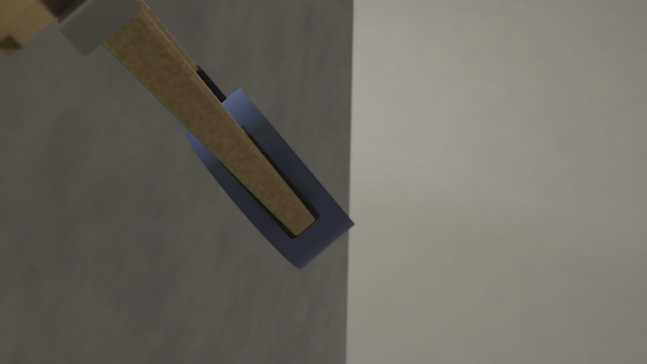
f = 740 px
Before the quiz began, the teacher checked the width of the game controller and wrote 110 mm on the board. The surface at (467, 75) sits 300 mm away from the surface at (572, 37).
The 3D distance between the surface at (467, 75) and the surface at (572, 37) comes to 300 mm.
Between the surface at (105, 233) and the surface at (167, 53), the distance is 249 mm.
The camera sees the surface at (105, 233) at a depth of 343 mm.
